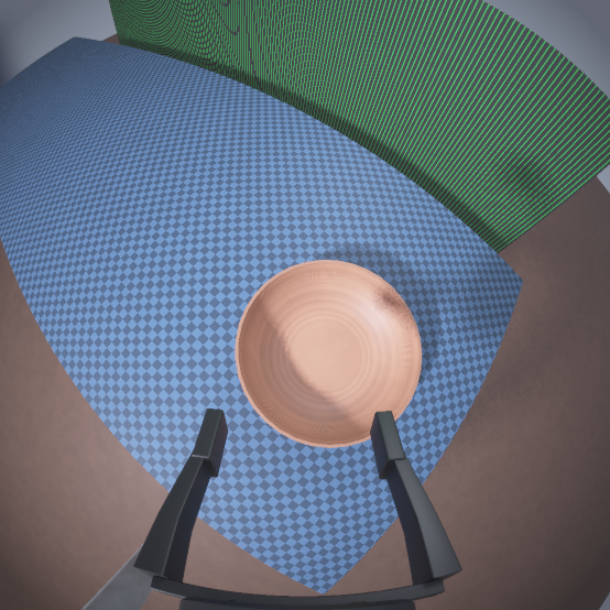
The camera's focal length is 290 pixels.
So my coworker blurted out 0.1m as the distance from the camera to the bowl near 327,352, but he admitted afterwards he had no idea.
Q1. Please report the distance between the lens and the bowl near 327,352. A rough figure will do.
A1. 0.31m

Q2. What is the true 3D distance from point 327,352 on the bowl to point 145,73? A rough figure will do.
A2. 0.73m

